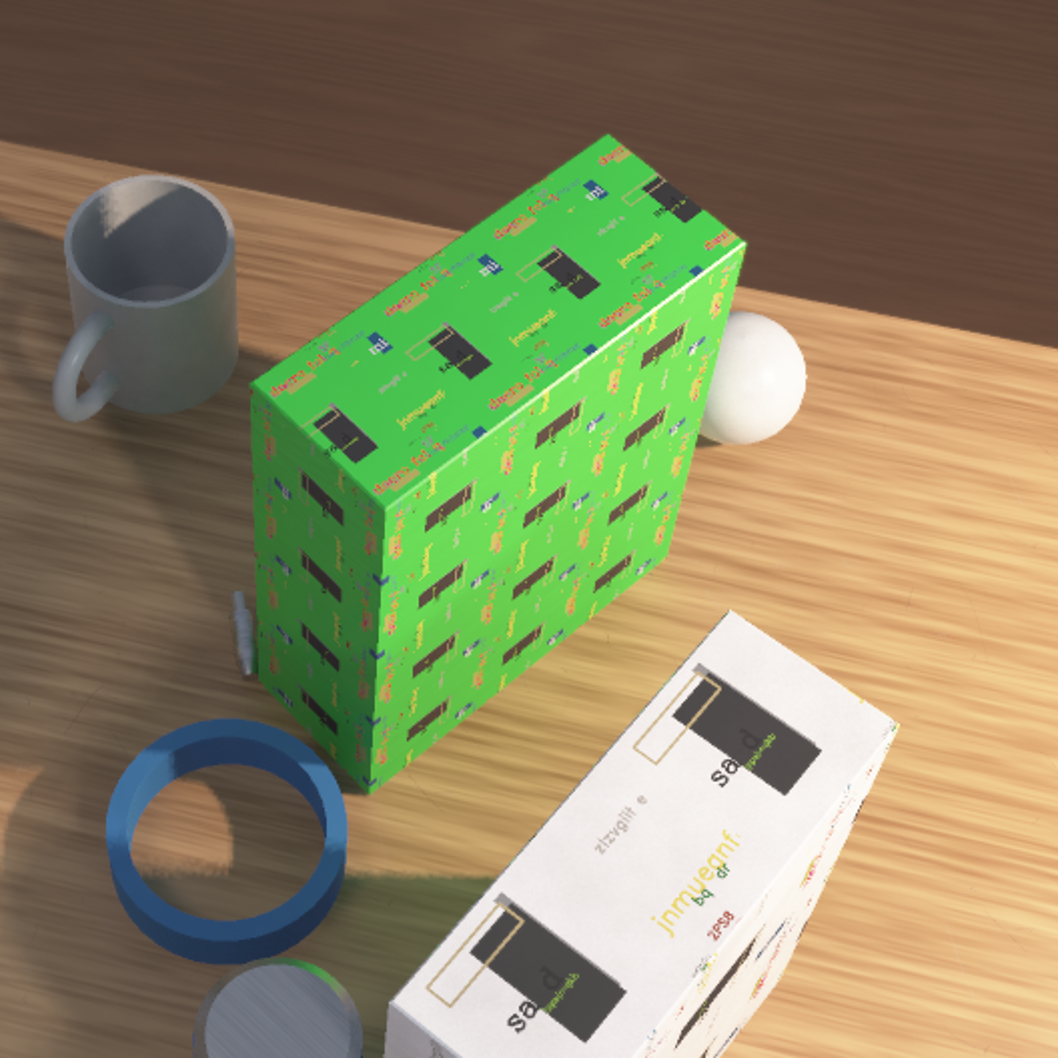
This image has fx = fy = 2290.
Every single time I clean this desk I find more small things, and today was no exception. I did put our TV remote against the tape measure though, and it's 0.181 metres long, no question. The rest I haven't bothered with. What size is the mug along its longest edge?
0.101 metres
